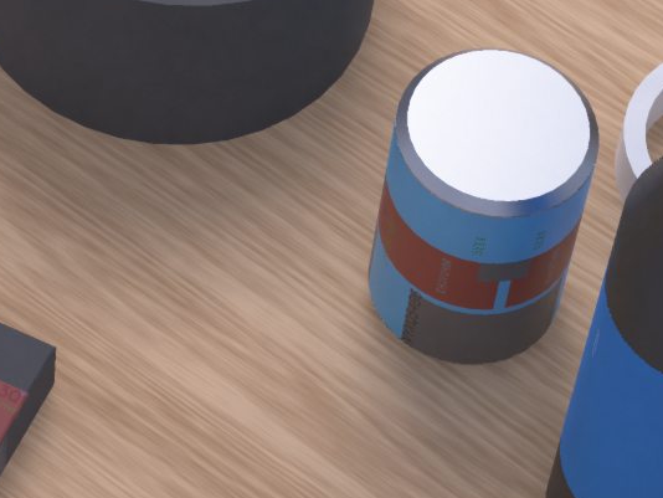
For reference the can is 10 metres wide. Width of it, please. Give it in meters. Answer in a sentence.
It looks closer to 0.07 metres, so I'd double-check that 10 metres.

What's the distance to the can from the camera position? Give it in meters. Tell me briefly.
1.35 metres from the camera.

